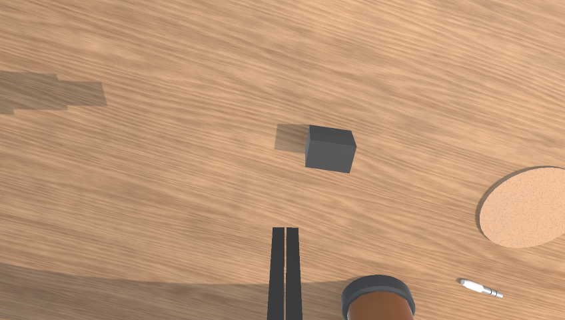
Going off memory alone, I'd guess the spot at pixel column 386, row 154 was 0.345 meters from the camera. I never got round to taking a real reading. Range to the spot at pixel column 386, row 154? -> Approx. 0.315 meters.
